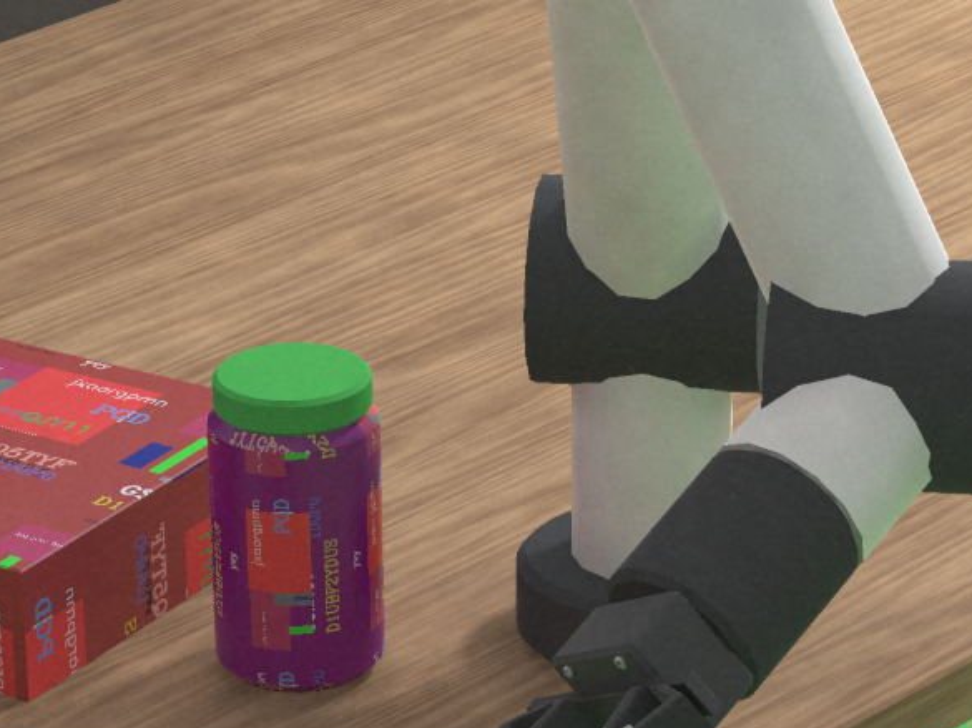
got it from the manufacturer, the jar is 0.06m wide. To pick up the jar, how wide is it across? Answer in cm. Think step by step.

Actual size ≈ 6.0 cm (as stated)
So the width is 6.0 cm.
